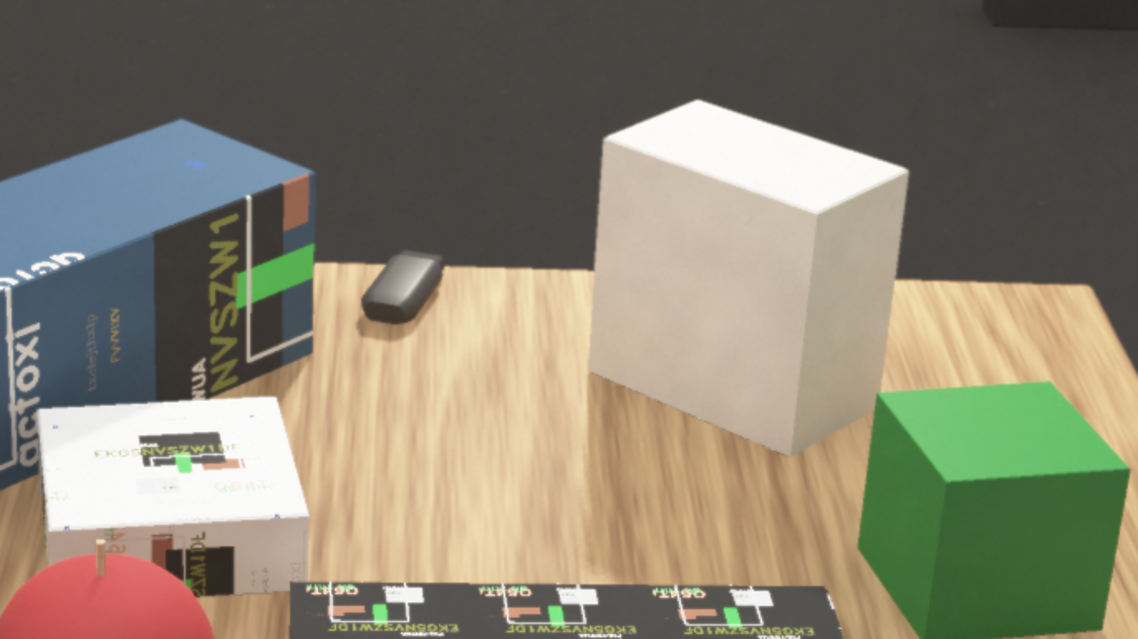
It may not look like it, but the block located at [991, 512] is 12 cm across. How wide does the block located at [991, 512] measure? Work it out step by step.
Physical size = 12.0 cm, as given
No estimate is needed, so the answer is 12.0 cm.
